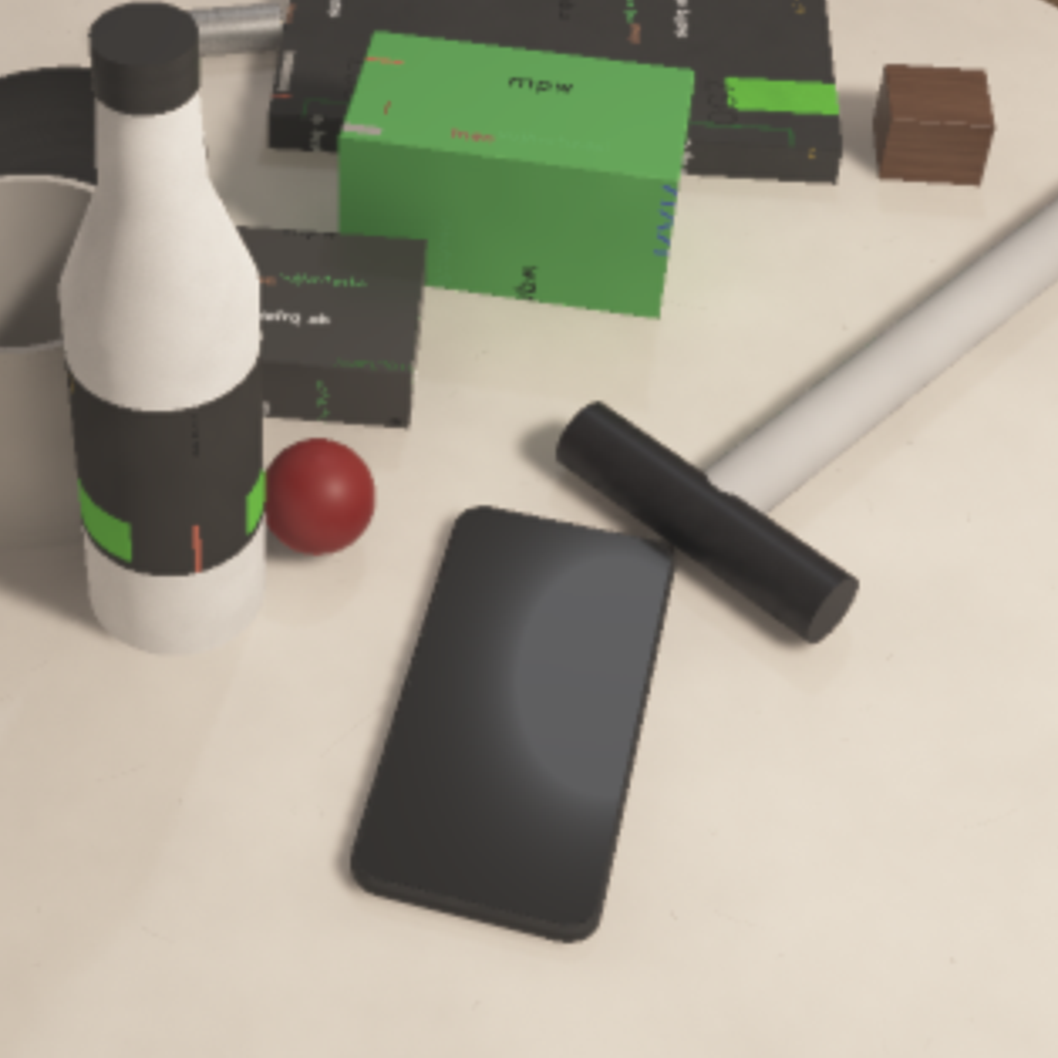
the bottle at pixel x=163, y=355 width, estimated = 5.6 cm.
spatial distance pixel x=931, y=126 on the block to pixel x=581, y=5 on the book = 16.4 cm.
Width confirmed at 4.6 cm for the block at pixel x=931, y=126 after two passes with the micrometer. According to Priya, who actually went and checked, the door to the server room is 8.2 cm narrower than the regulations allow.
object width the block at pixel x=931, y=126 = 4.6 cm.
